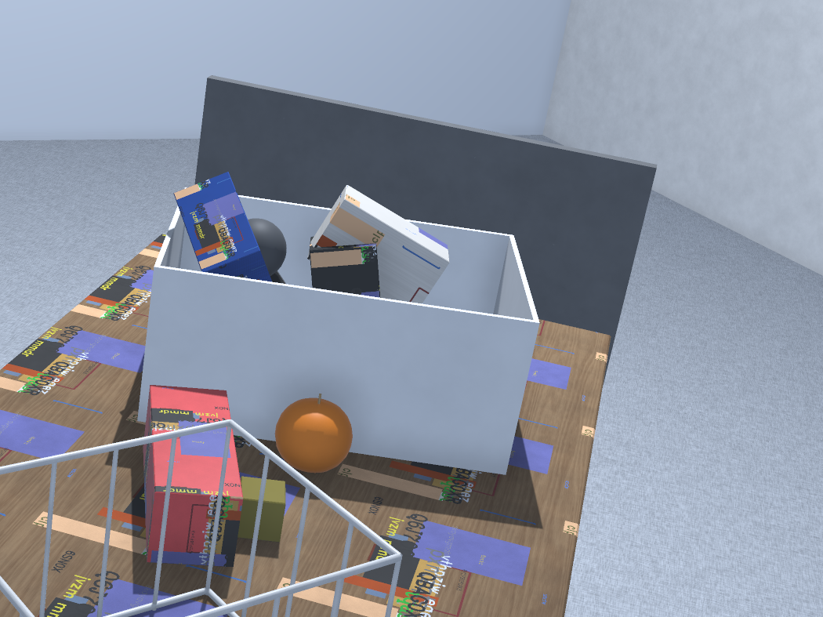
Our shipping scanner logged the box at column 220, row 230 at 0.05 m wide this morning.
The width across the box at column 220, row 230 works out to 0.05 m.
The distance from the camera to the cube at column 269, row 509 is 1.04 m.
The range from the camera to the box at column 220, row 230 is 1.18 m.
